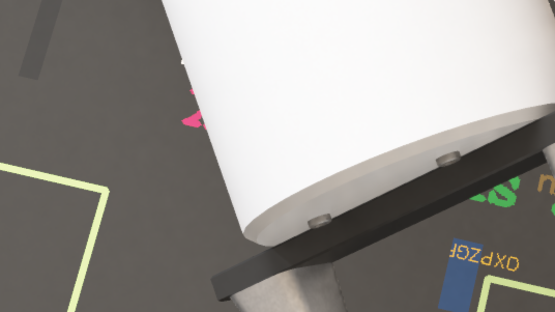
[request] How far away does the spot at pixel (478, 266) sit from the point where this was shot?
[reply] 72.9cm
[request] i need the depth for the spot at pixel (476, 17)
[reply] 37.4cm
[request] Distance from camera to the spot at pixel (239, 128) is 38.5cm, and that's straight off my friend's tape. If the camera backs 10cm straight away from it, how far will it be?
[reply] 48.5cm
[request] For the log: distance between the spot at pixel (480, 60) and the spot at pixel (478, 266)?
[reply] 36.5cm
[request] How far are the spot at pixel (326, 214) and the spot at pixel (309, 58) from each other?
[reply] 4cm
